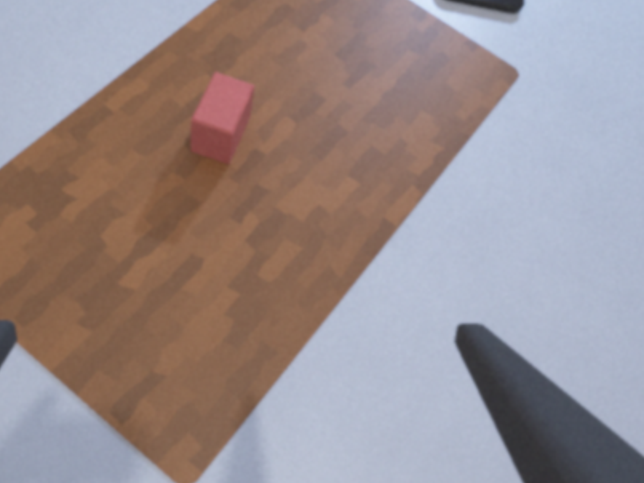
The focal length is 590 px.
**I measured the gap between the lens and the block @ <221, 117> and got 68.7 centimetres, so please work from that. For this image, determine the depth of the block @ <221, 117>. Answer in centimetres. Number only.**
68.7

